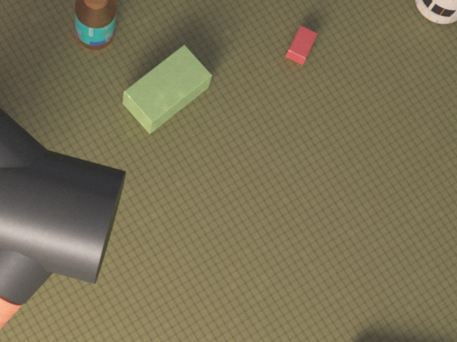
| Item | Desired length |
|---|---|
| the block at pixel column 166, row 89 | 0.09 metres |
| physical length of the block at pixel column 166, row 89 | 0.11 metres |
